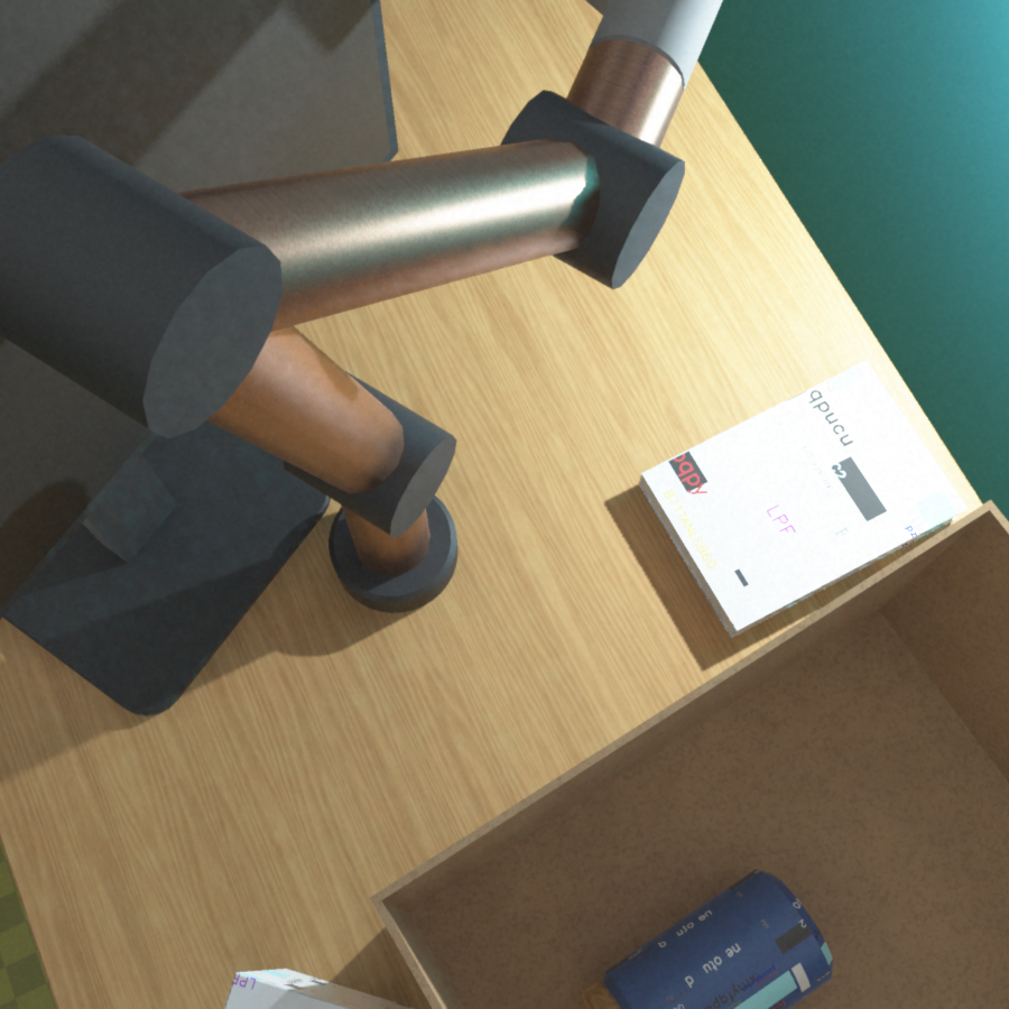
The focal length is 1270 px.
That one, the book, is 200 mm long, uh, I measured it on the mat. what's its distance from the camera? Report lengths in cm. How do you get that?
Physical size = 20.0 cm (given)
Endpoints: (682, 557), (916, 433)
Apparent size = √((916 − 682)² + (557 − 433)²) = 265 px
Distance = focal length × physical size / apparent size = 1270 × 20.0 / 265 = 95.8 cm
